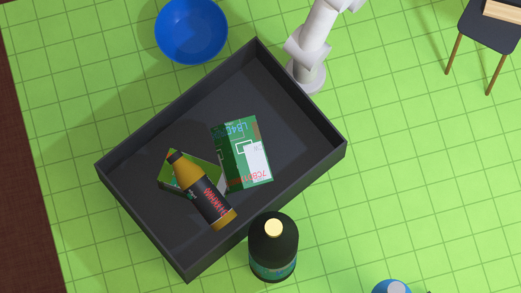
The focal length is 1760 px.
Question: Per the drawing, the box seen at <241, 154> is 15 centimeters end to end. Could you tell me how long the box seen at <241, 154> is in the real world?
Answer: It's 15 centimeters, as stated.

